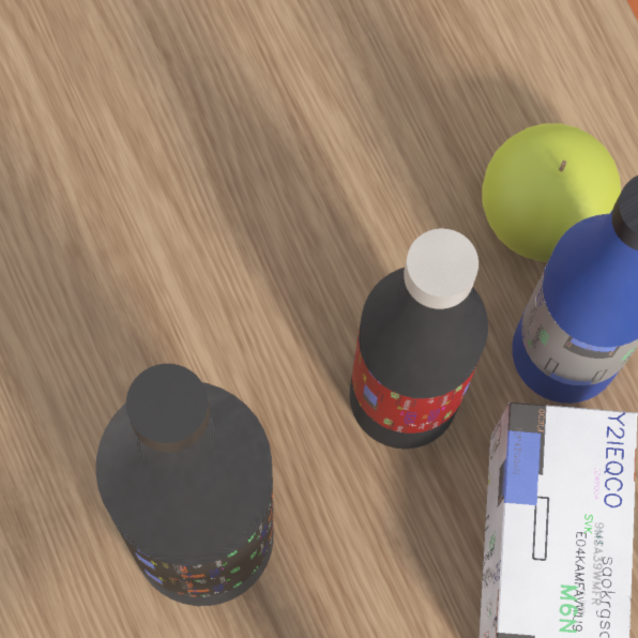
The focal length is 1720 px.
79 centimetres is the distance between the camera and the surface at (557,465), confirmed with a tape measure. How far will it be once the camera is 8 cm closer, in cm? It works out to 71 cm.
